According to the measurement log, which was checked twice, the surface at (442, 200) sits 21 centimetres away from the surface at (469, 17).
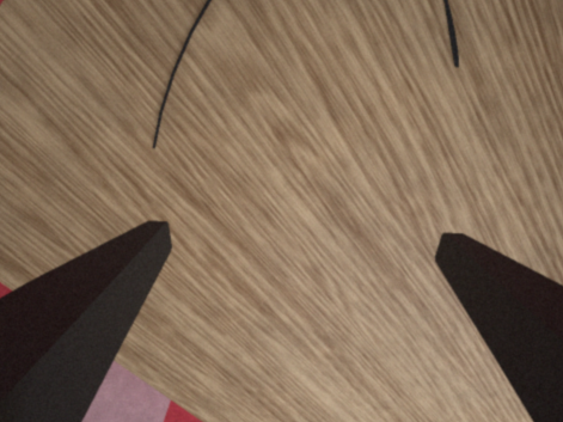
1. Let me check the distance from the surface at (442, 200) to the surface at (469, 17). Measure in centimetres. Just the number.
21
